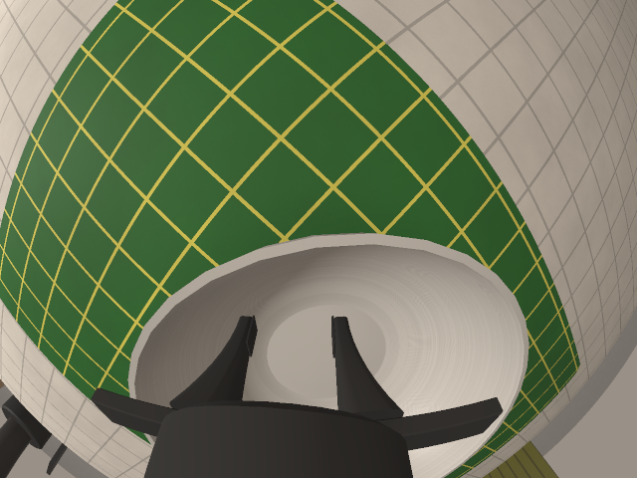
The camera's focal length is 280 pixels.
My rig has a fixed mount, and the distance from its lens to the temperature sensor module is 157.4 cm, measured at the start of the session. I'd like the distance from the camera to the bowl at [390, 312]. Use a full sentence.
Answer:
The distance from the camera to the bowl at [390, 312] is 15.1 cm.
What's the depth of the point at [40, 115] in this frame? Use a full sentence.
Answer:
The scene depth at the point at [40, 115] is 10.9 cm.
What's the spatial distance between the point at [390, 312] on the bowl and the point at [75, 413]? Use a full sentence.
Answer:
Going straight from the point at [390, 312] on the bowl to the point at [75, 413] covers 33.7 cm.
